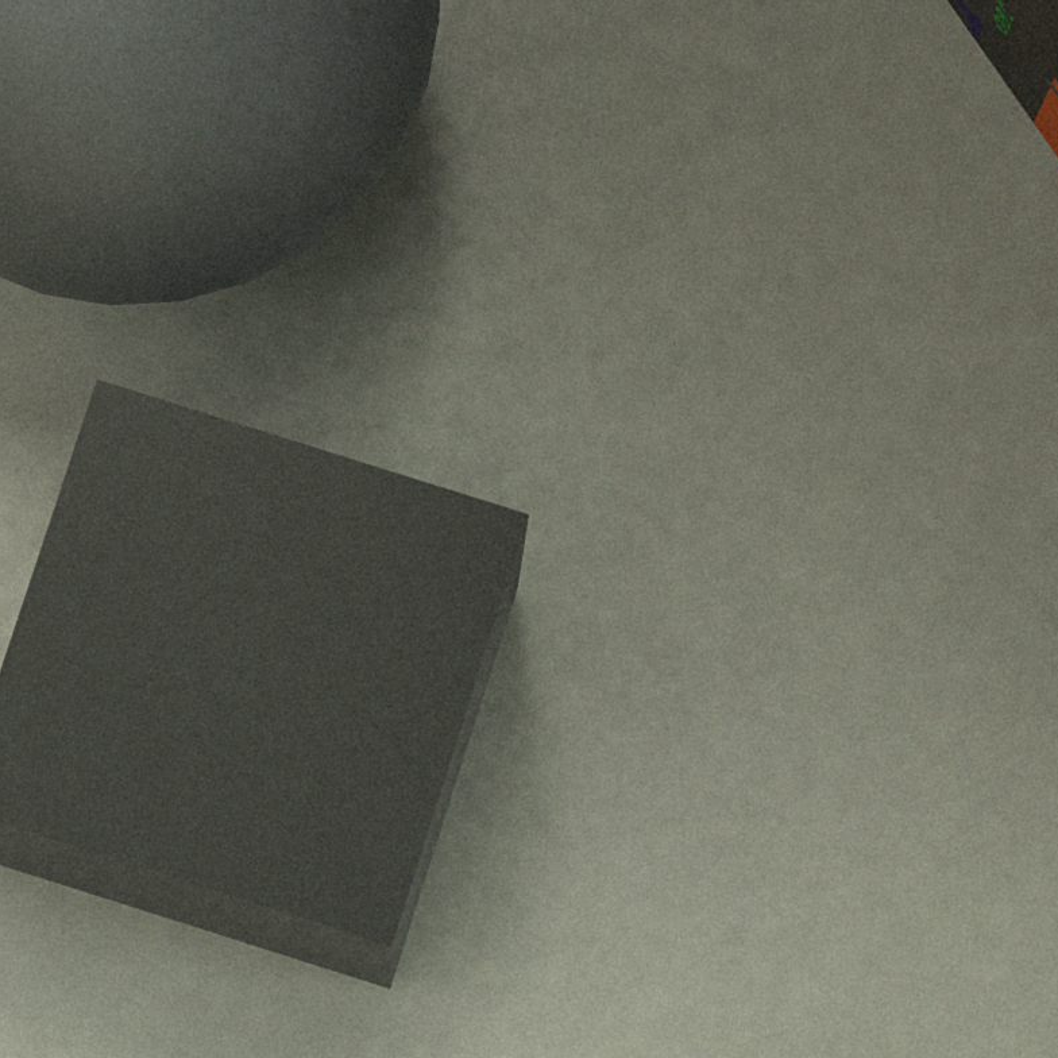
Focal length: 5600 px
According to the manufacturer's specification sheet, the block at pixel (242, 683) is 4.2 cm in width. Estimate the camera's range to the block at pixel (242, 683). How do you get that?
Physical size = 4.2 cm (given)
Opposite edges: (21, 612), (464, 753)
Apparent size = √((464 - 21)² + (753 - 612)²) = 465 px
Distance from the camera = focal length × physical size / apparent size = 5600 × 4.2 / 465 = 50.6 cm
